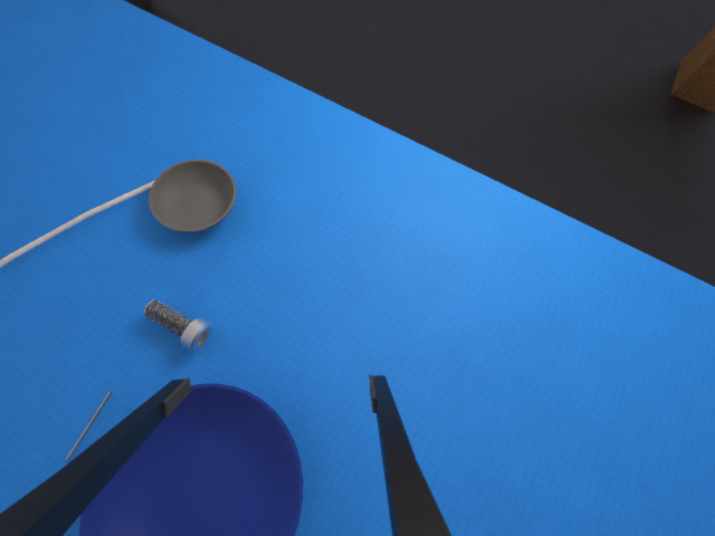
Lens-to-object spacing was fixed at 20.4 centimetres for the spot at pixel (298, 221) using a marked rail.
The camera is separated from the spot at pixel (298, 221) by 20.4 centimetres.
